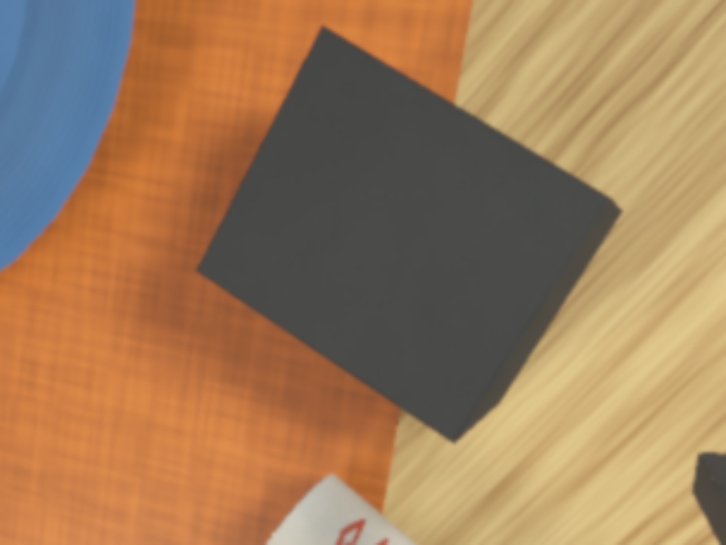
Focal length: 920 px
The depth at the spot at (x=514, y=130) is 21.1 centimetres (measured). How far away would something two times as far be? 42.2 centimetres.
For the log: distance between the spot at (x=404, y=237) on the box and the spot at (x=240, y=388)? 8.5 centimetres.
